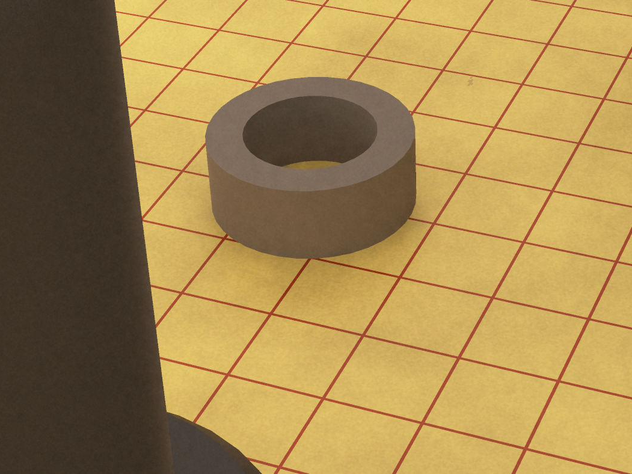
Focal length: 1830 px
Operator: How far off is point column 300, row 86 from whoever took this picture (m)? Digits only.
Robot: 0.448
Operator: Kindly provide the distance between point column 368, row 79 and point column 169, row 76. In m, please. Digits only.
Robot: 0.054
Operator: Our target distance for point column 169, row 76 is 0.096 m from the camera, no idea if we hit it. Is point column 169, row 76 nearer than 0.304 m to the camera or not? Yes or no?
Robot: No.
